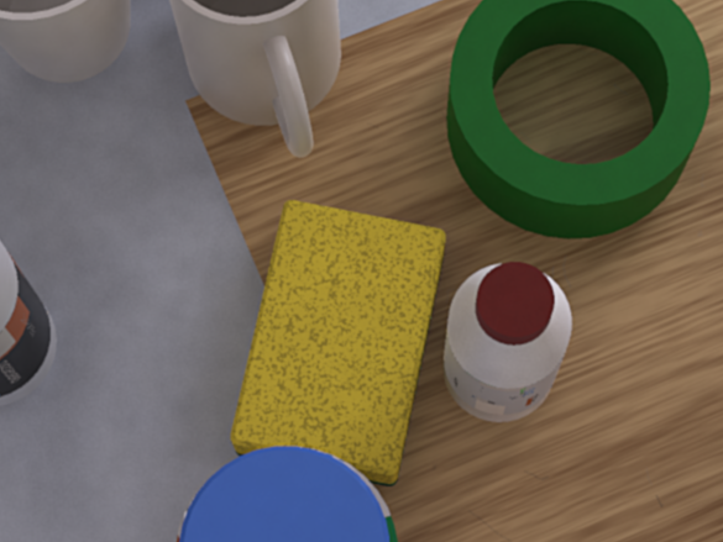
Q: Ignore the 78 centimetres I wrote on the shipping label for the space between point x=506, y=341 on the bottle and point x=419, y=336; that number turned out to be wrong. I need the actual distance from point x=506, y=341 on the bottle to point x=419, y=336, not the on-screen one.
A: 8.1 centimetres
